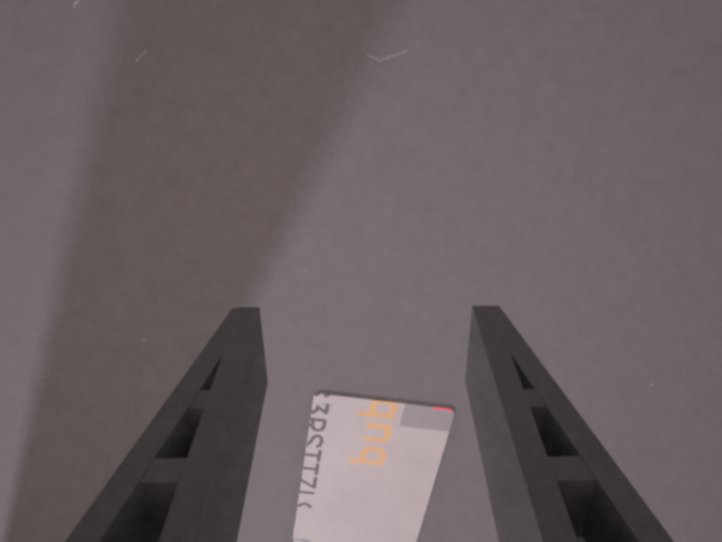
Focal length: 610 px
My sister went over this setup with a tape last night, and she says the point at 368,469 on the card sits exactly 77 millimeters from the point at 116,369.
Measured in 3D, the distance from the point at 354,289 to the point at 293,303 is 16 millimeters.
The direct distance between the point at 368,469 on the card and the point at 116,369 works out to 77 millimeters.
